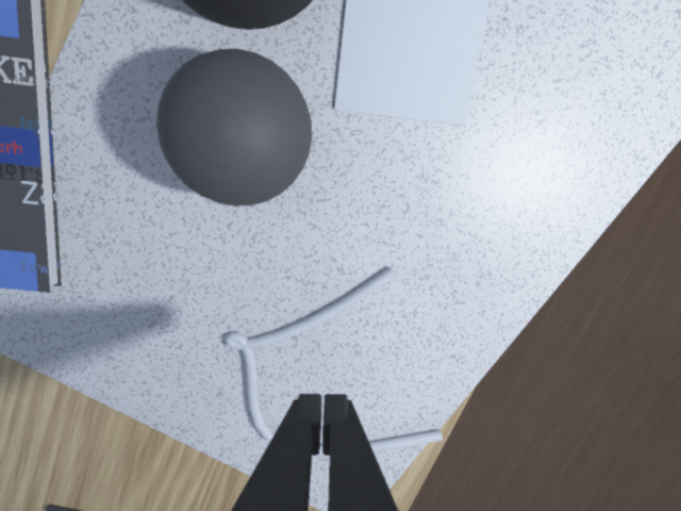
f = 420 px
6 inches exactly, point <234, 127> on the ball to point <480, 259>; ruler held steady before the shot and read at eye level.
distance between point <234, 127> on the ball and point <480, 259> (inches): 6
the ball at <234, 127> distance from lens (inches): 6
